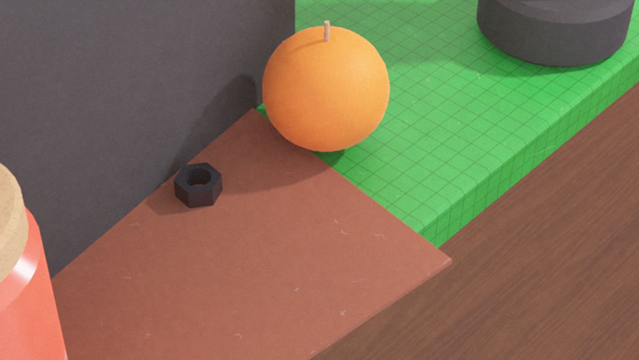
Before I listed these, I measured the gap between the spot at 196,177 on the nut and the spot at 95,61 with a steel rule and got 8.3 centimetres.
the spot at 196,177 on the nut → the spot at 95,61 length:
8.3 centimetres.
